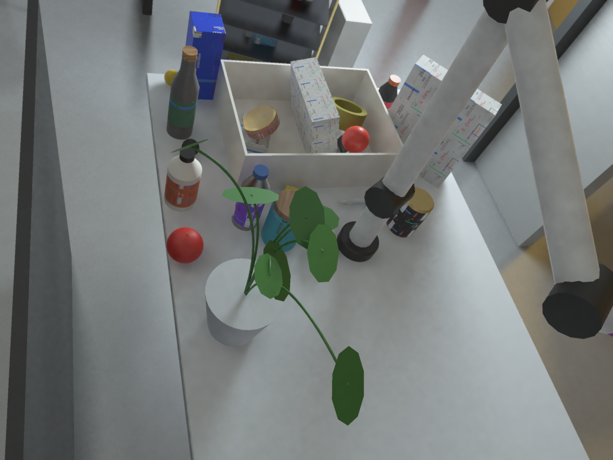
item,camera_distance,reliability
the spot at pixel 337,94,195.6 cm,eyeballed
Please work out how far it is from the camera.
about 144.2 cm
